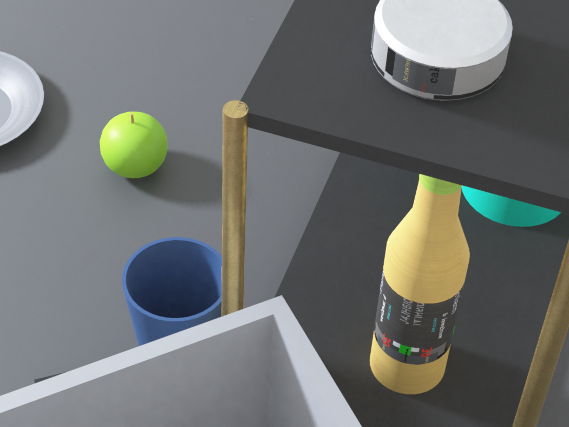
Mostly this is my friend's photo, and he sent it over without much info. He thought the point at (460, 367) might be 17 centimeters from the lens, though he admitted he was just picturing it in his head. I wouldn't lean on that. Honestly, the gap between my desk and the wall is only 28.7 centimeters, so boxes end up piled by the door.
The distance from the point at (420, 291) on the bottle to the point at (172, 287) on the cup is 21.4 centimeters.
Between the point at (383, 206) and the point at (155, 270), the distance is 24 centimeters.
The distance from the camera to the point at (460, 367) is 107.3 centimeters.
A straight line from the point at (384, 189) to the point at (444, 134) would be 38.8 centimeters long.
